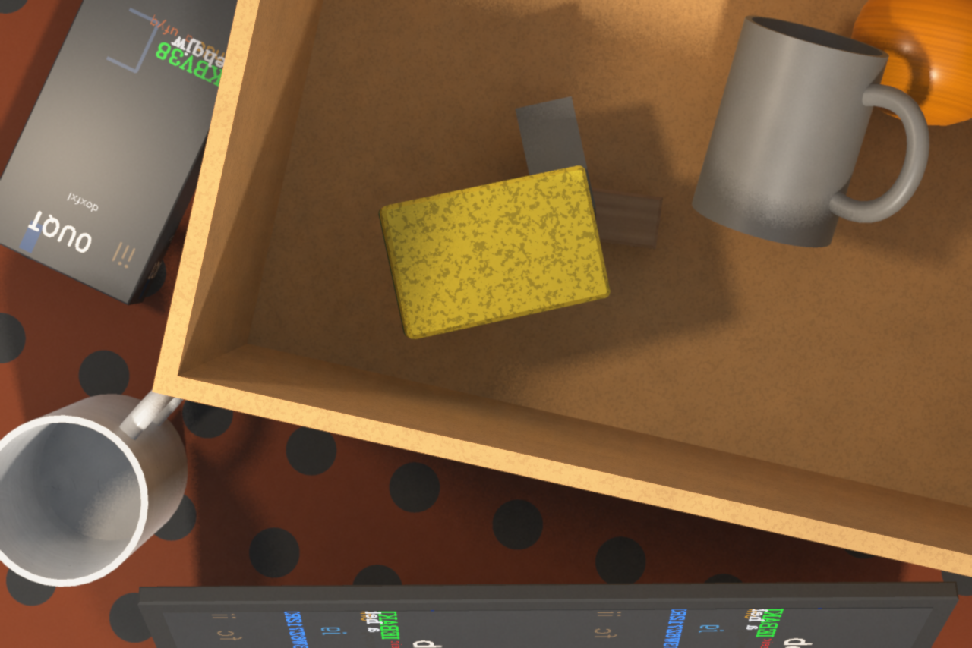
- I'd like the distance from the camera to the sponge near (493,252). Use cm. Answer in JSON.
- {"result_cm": 85.8}
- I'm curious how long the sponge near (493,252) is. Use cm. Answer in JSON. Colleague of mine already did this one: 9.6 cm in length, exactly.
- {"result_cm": 9.6}
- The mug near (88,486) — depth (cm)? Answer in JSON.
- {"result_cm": 95.9}
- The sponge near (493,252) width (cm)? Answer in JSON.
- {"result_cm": 6.1}
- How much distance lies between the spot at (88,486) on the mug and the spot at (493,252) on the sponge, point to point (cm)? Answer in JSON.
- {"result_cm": 25.4}
